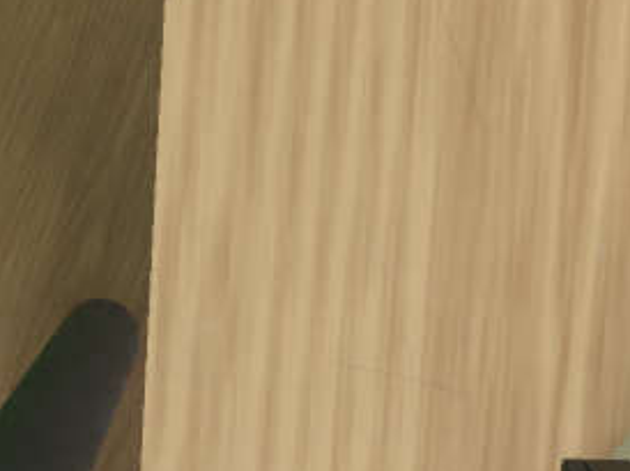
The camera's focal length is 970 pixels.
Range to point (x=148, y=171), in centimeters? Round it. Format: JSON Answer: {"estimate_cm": 107}
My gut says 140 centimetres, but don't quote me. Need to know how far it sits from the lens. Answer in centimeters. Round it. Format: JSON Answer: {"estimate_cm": 107}
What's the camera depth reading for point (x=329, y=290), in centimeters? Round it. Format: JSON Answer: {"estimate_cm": 30}
